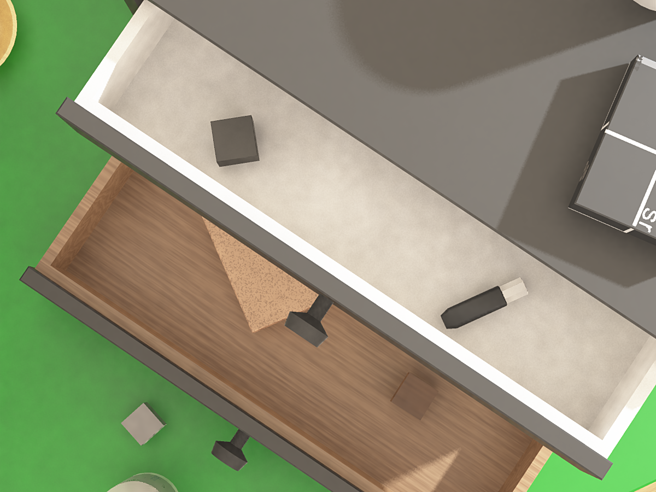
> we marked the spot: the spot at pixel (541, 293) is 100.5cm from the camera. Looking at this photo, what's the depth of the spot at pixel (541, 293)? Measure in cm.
100.5
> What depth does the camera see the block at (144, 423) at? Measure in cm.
119
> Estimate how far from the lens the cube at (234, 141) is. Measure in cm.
98.7
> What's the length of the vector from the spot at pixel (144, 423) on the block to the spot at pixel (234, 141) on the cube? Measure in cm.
29.3
